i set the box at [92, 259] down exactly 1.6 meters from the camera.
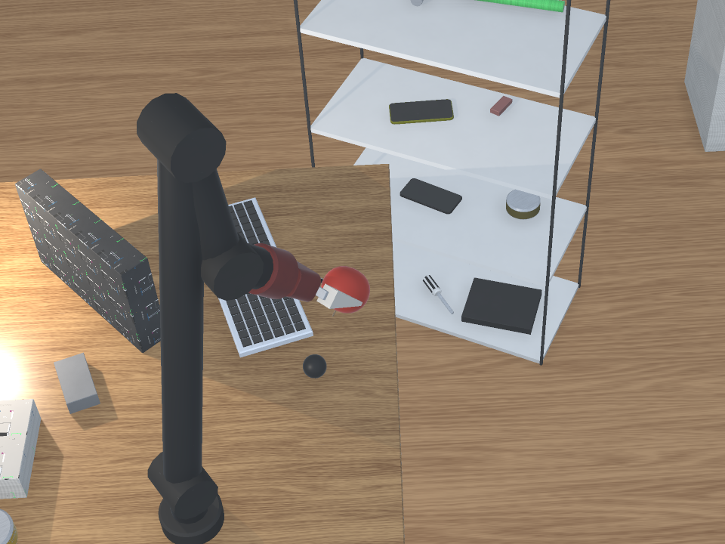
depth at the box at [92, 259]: 1.6 meters.
